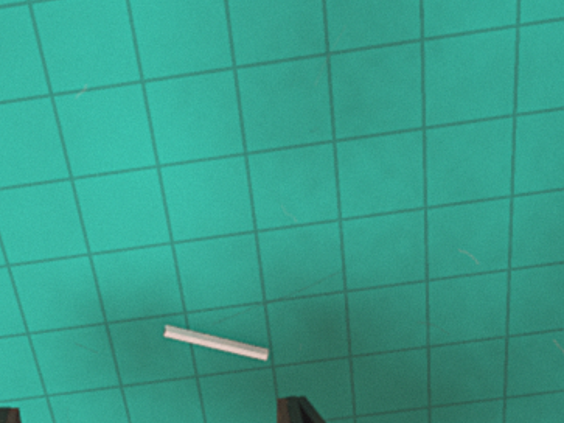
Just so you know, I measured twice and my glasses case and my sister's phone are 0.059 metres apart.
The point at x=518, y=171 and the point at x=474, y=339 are 0.061 metres apart.
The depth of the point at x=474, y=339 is 0.268 metres.
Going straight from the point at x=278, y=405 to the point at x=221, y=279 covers 0.103 metres.
